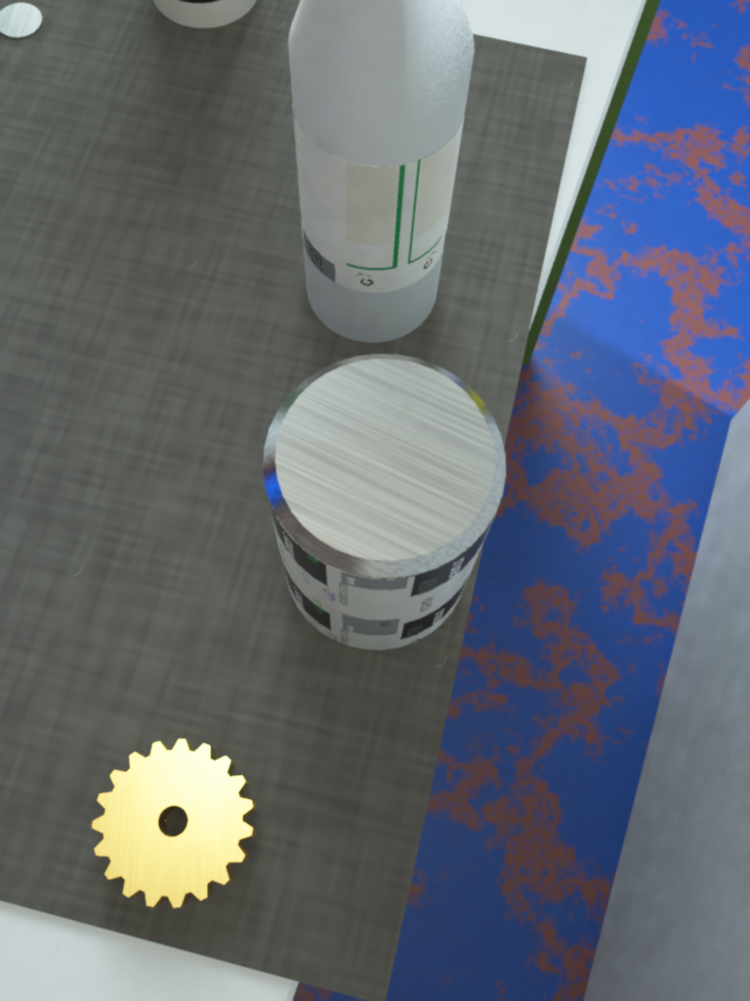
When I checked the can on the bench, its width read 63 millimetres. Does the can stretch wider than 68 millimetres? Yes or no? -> No
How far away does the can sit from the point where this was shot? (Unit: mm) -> Approximately 247 millimetres
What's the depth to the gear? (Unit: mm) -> Approximately 294 millimetres
